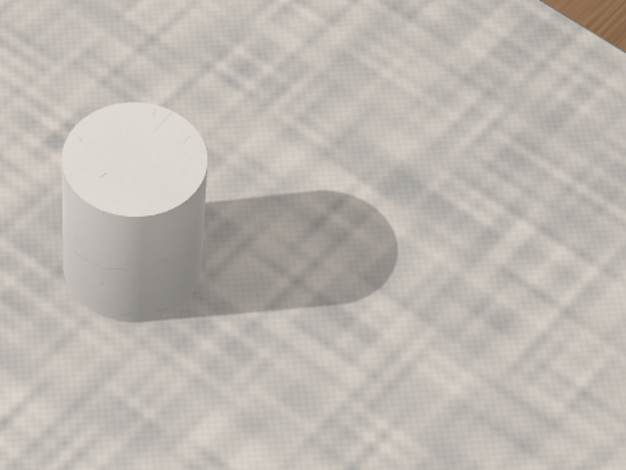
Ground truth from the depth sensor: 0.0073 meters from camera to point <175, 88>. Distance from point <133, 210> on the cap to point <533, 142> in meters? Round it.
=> About 0.08 meters.
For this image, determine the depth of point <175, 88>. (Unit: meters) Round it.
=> Roughly 0.46 meters. The 0.0073 meters figure must have the wrong number or unit.
